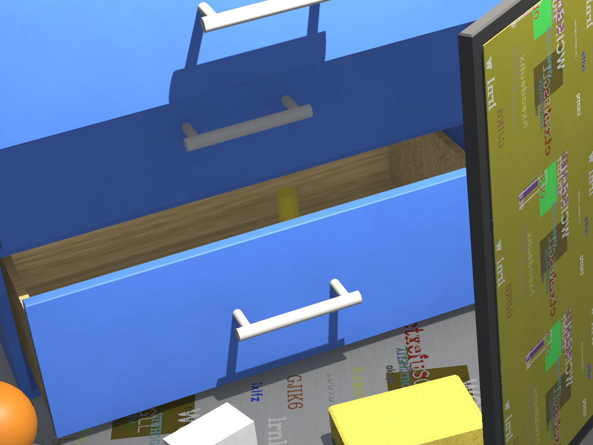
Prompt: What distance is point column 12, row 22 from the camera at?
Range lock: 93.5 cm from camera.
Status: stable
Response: 93.5 cm

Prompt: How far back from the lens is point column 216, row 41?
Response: 99.3 cm

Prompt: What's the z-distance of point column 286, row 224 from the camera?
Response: 113.1 cm

